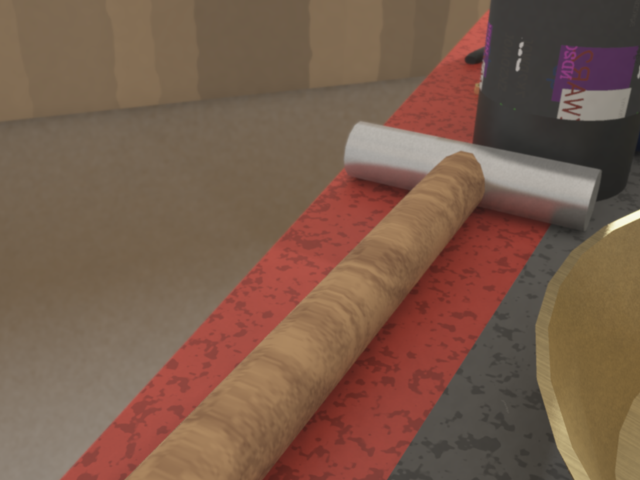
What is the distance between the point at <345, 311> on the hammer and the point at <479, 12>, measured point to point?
3604 mm

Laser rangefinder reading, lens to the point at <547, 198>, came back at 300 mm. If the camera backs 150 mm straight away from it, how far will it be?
450 mm

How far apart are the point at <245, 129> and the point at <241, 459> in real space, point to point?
2732 mm

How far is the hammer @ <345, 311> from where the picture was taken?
216 mm

